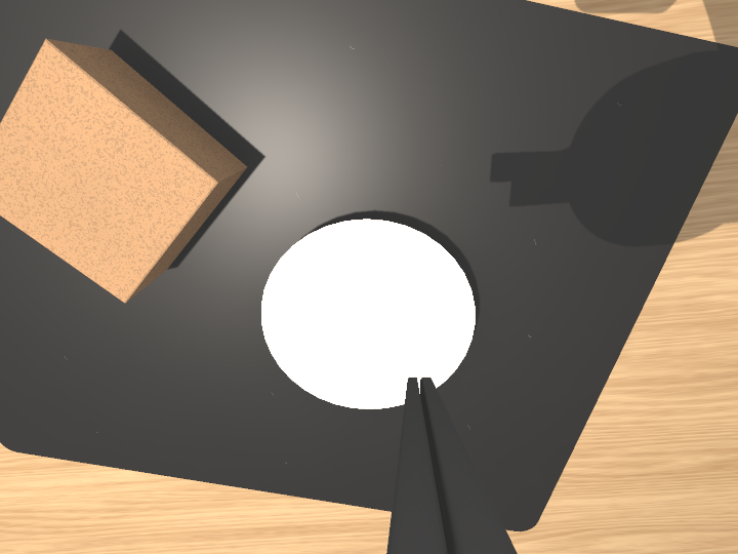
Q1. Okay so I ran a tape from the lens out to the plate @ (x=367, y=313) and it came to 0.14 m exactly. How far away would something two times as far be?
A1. 0.28 m

